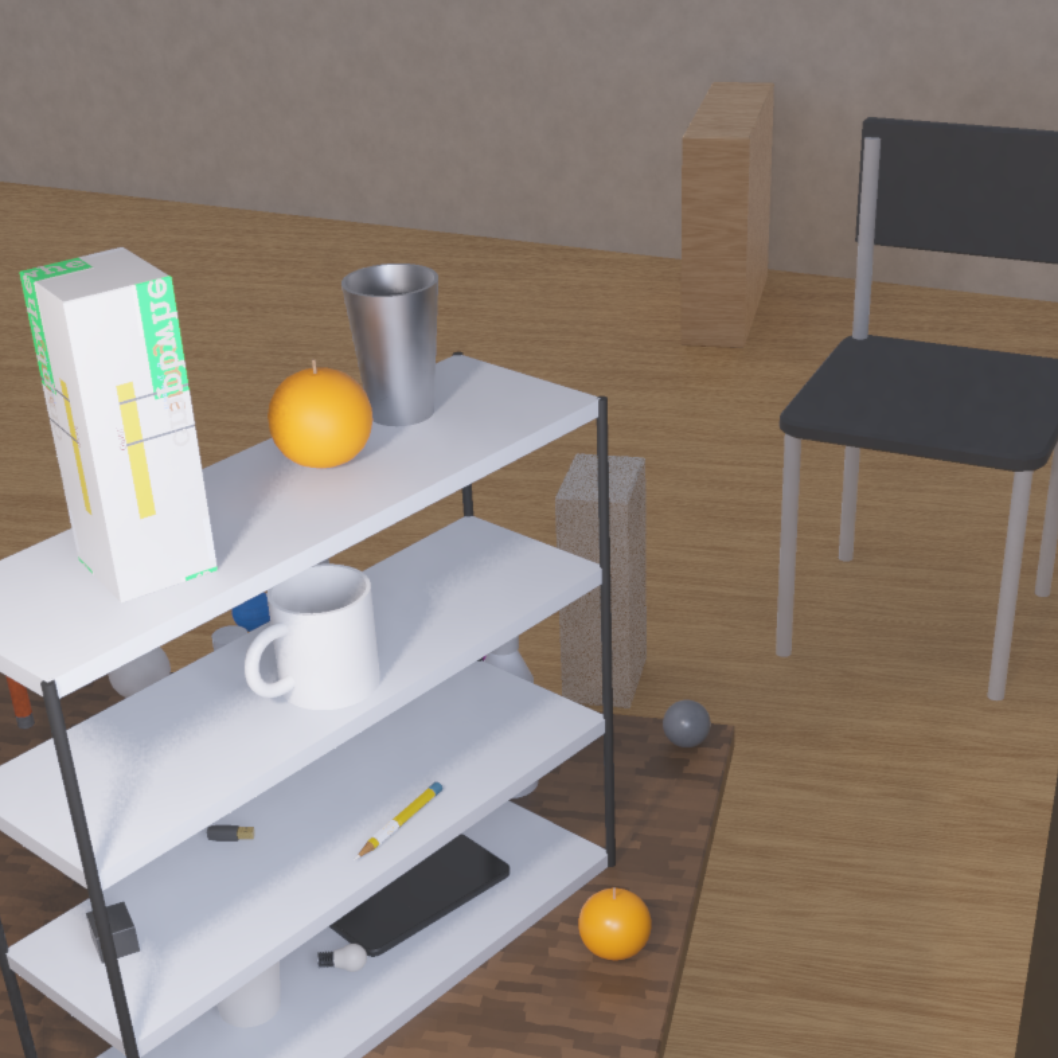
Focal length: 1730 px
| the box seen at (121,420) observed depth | 101.6 cm |
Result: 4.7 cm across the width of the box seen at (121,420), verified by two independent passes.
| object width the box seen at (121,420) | 4.7 cm |
